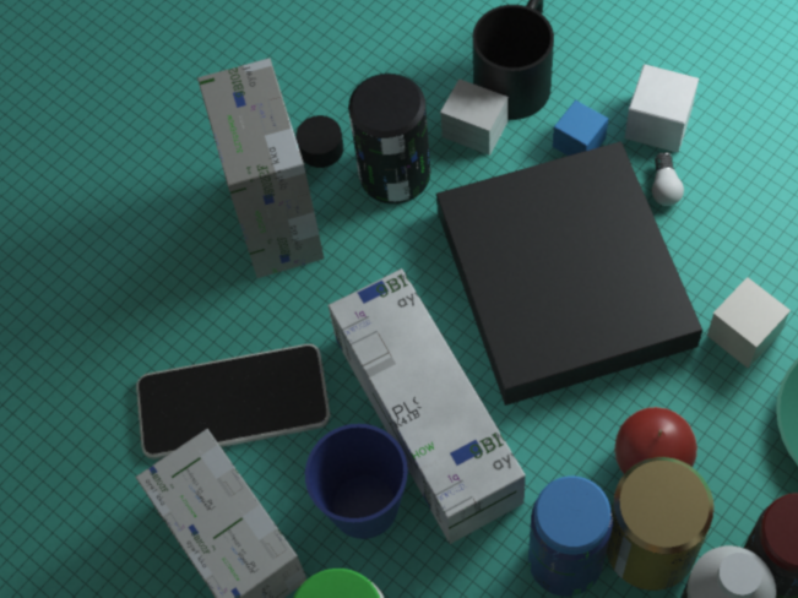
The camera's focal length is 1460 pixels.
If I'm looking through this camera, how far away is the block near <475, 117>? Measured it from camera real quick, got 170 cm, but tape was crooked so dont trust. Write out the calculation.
Actual size: about 5.9 cm
Endpoints: (445, 105), (504, 128)
Size in the image = sqrt((504 - 445)^2 + (128 - 105)^2) = 63 px
Distance from the camera = focal length * actual size / size in the image = 1460 * 5.9 / 63 = 136.7 cm
